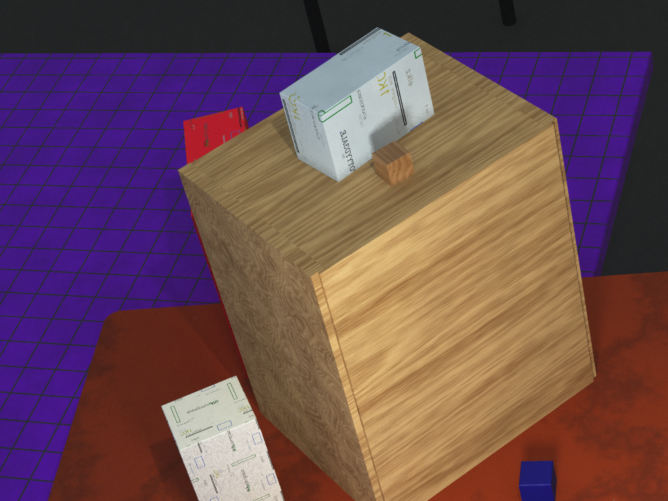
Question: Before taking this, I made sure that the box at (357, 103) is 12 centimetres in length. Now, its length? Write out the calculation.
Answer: True size: about 12.0 cm (given)
So the length is 12.0 cm.
